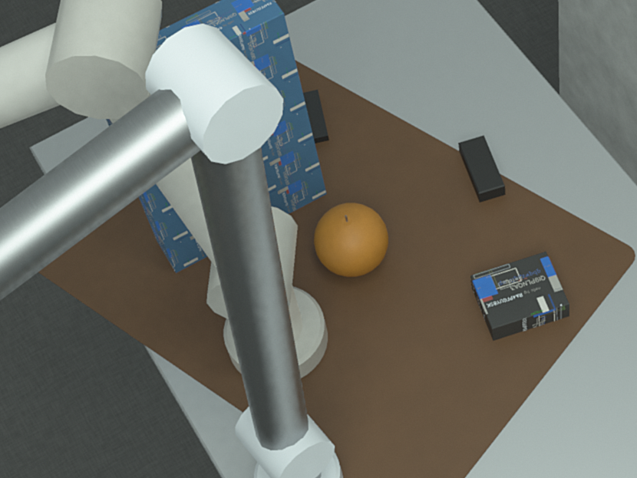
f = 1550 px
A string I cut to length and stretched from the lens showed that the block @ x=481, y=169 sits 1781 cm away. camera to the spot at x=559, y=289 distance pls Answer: 1673 millimeters
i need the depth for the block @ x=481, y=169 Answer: That 1781 cm doesn't fit this picture. I'd estimate 1781 millimeters.
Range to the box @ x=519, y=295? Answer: 1675 millimeters
